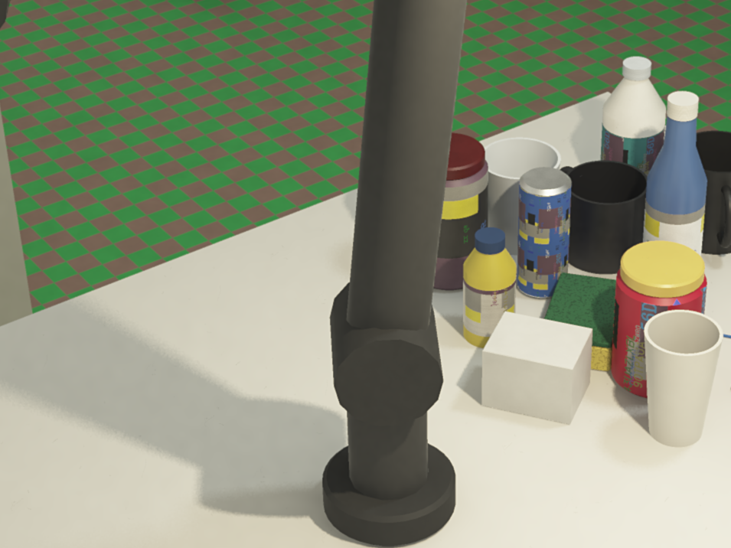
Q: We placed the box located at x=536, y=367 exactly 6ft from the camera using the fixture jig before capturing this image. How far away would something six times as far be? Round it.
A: 36ft
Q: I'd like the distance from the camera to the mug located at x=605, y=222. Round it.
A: 7ft
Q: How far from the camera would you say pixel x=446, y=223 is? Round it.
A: 7ft
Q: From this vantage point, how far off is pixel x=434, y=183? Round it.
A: 5ft
